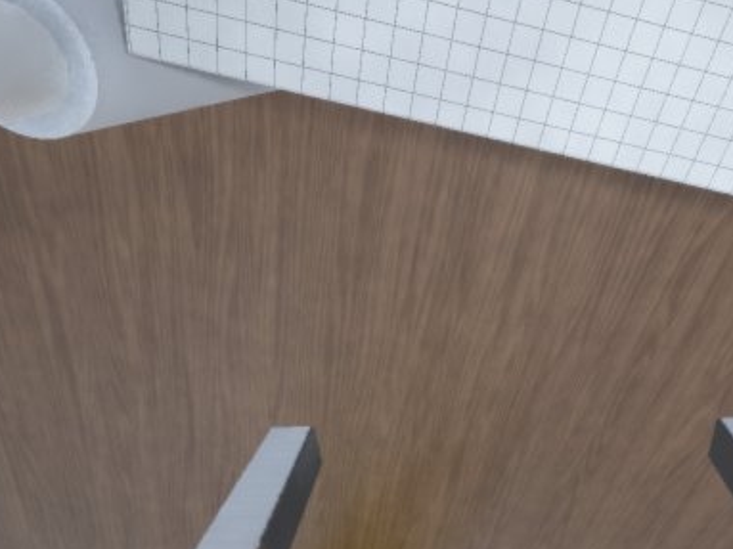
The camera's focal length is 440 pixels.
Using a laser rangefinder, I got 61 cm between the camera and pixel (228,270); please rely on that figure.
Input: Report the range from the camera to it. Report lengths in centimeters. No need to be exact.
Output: 61 cm from the camera.
